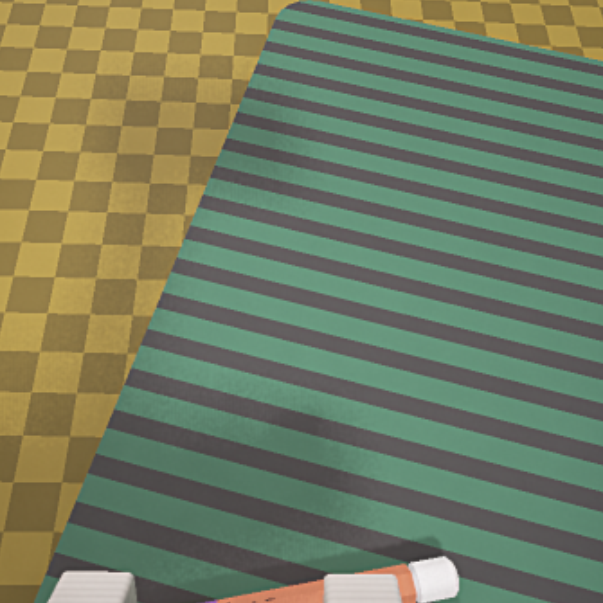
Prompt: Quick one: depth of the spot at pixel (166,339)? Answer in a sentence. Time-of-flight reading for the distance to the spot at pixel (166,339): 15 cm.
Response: The stated value is 15 cm.

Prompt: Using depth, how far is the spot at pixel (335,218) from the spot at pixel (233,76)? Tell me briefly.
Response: 6.7 cm

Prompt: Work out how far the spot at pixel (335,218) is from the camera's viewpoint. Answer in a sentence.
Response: That's 17.2 cm.

